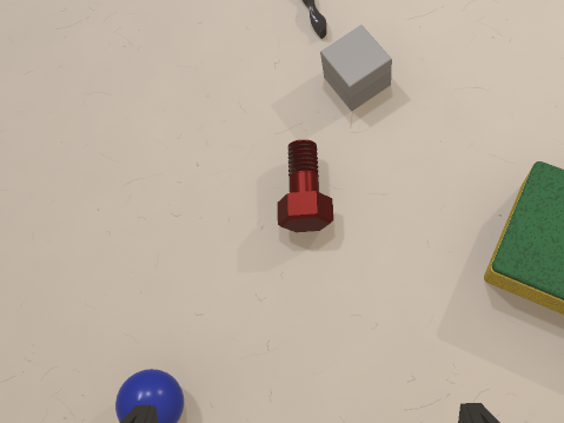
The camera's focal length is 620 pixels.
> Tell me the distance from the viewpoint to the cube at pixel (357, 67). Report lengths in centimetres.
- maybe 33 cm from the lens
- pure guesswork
40.5
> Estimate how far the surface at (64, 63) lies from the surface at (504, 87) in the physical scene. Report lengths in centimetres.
32.5
